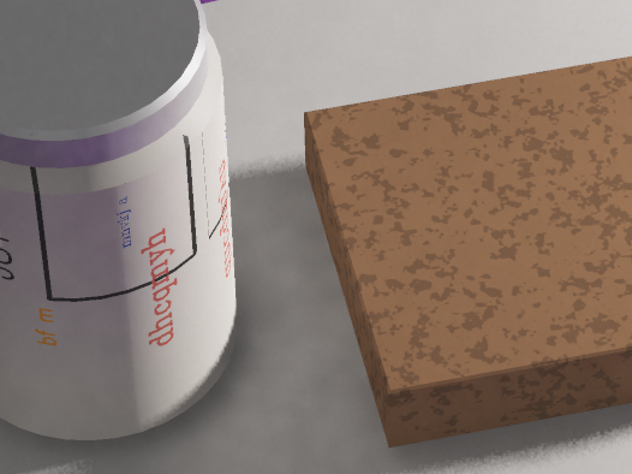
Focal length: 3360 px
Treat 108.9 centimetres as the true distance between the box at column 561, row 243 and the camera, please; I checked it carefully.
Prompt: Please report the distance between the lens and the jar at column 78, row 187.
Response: About 98.2 centimetres.

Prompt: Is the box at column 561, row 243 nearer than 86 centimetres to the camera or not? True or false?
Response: False.

